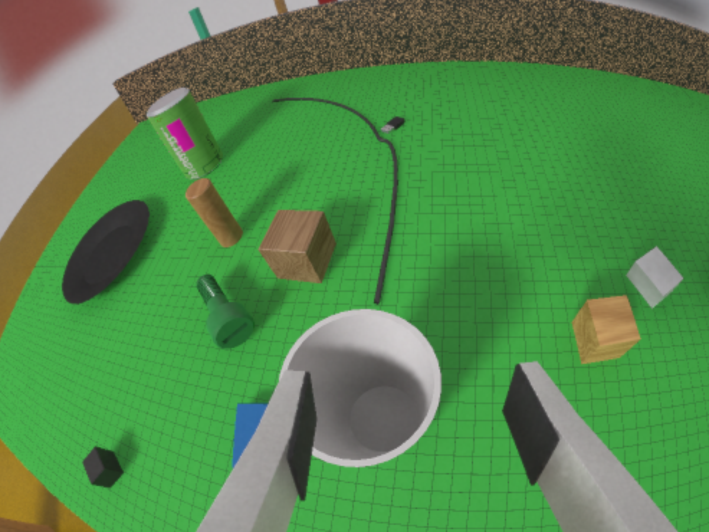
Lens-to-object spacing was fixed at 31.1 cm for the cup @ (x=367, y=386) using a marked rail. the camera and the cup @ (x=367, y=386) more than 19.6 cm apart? Yes.
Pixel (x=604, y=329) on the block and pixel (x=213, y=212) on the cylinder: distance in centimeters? 46.9 cm.
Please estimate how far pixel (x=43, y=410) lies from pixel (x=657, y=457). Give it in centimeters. 84.7 cm.
